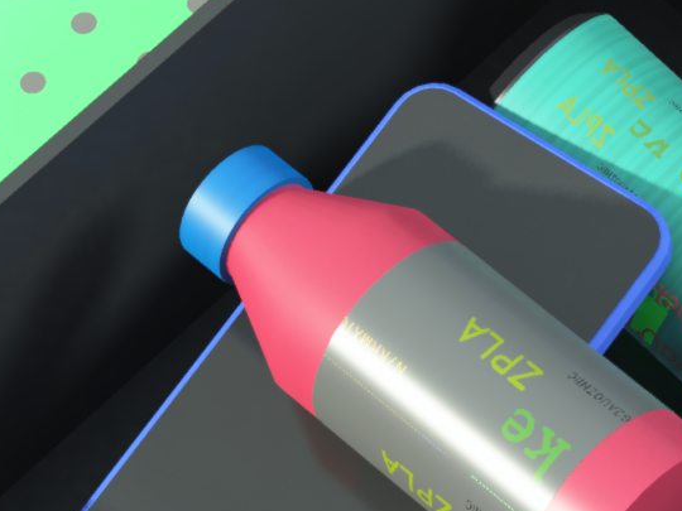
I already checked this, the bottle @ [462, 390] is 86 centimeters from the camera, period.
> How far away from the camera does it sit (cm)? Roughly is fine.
86 centimeters
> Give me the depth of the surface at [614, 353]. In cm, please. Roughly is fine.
99 centimeters
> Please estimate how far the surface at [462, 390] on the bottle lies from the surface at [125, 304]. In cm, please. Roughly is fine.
13 centimeters
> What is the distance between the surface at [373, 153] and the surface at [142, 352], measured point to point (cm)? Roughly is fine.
9 centimeters
